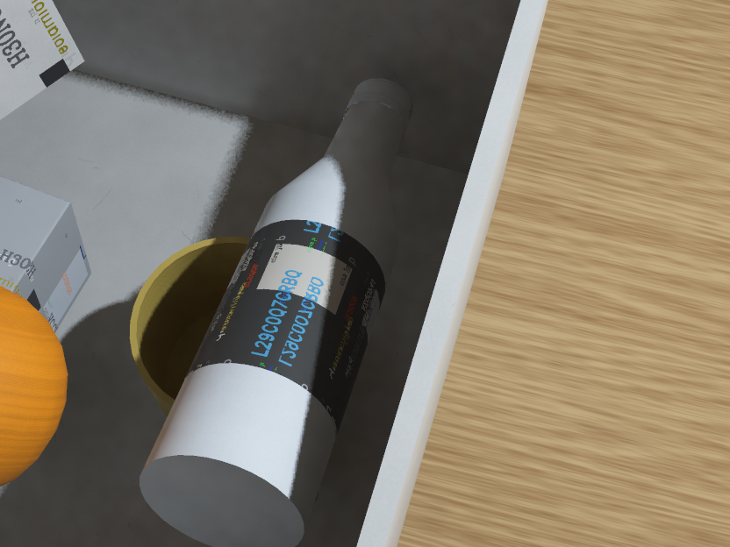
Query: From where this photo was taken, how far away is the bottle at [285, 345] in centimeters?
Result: 39.7
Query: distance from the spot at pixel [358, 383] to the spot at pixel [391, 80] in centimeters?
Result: 15.2
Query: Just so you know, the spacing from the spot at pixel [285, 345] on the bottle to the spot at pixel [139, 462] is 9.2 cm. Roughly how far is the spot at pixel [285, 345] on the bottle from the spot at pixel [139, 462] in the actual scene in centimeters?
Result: 9.2
